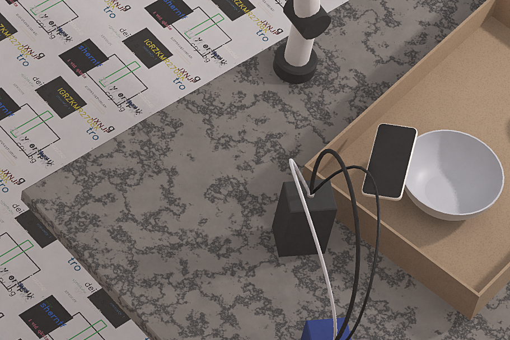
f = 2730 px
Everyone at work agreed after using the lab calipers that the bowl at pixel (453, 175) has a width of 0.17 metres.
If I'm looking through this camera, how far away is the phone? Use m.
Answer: 4.79
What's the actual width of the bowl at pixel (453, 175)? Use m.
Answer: 0.17
